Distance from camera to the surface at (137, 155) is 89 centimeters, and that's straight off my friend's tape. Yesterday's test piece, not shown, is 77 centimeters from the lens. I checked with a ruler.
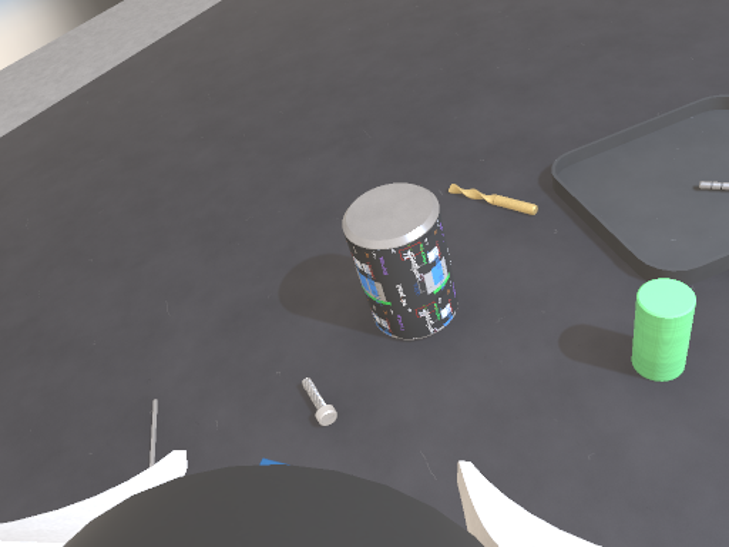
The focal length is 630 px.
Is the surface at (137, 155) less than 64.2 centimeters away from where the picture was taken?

No.

